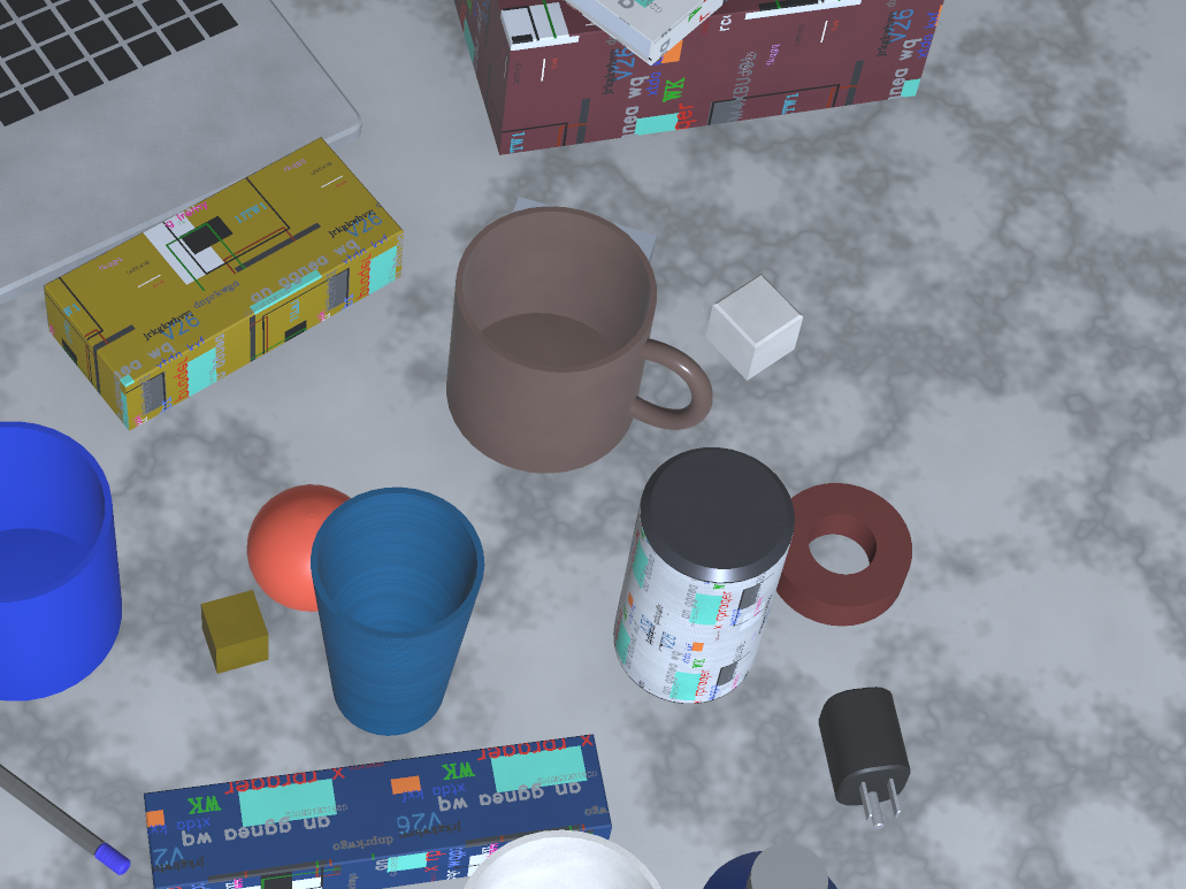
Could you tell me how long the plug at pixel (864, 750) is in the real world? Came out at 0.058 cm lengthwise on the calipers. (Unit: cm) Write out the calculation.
0.058 cm can't be right, so I'll go by the picture.
Depth ≈ 125.1 cm
Opposite edges: (851, 690), (882, 826)
Apparent size = √((882 − 851)² + (826 − 690)²) = 139 px
Focal length ≈ 2840 px
Actual size = depth × apparent size / focal length = 125.1 × 139 / 2840 = 6.1 cm
